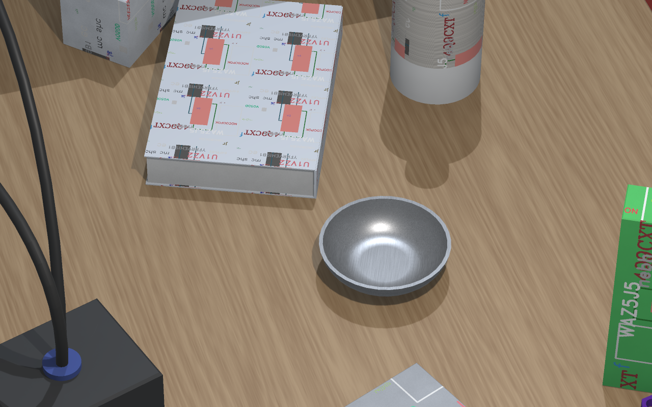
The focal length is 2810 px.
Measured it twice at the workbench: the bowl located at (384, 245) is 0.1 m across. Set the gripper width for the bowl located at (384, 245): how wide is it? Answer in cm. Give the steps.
Actual size: about 10.0 cm (given)
So the width is 10.0 cm.
